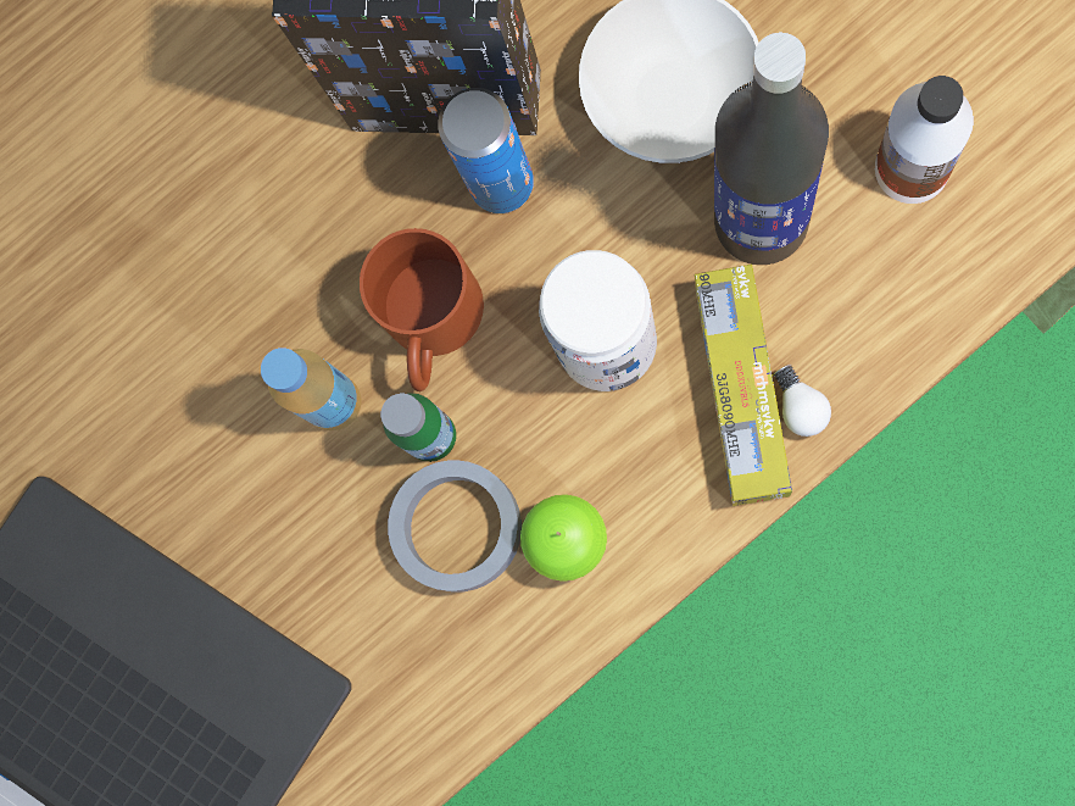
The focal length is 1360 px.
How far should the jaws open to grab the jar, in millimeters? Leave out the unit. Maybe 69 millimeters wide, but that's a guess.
77
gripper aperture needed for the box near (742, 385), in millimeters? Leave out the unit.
45
